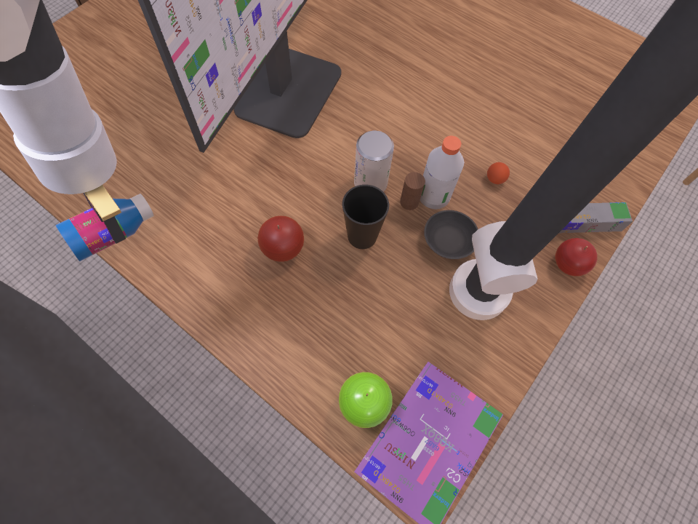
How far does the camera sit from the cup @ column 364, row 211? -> 87.3 cm.
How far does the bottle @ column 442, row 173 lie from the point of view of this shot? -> 82.7 cm.
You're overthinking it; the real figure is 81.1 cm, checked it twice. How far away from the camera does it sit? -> 81.1 cm.
